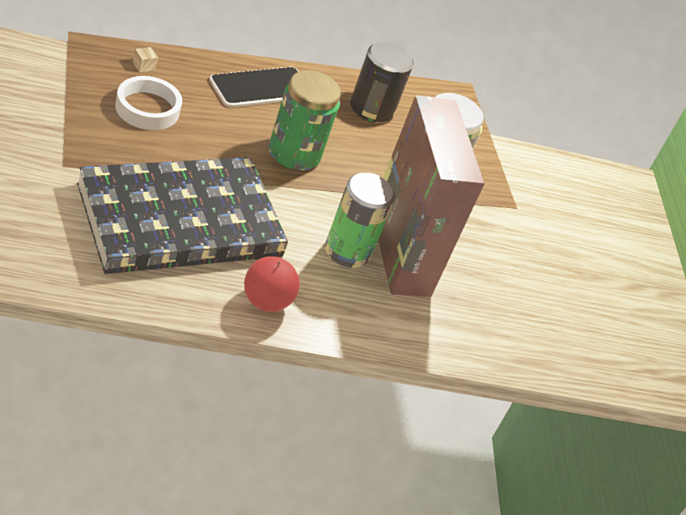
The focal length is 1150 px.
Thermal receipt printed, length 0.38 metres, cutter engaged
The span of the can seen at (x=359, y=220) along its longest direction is 0.13 metres.
